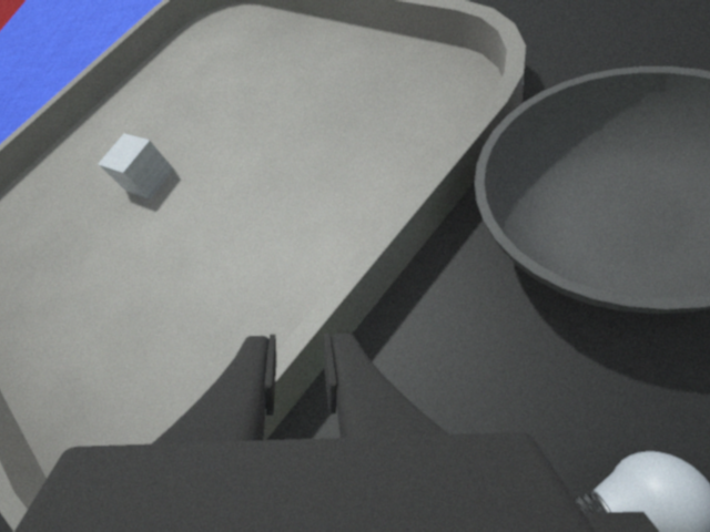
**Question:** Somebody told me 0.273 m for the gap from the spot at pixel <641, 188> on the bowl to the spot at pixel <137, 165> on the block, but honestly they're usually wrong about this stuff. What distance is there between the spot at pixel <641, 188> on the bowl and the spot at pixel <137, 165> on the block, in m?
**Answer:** 0.223 m.

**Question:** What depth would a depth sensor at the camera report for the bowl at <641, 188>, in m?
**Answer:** 0.172 m.

